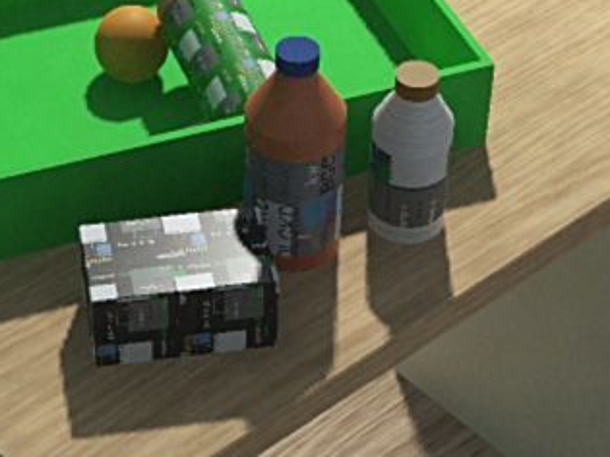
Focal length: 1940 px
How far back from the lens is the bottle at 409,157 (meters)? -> 1.34
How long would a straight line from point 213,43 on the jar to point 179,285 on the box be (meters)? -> 0.24
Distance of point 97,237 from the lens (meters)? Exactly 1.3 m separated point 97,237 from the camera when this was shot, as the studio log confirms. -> 1.3
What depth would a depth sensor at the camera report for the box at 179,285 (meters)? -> 1.27
